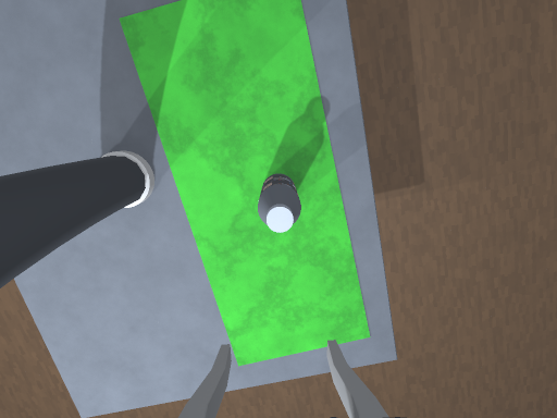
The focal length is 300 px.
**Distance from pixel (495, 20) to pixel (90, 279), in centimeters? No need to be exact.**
149

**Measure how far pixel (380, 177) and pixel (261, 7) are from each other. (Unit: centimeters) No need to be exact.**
93

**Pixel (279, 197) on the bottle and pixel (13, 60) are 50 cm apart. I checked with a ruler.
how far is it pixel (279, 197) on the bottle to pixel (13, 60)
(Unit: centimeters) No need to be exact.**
50

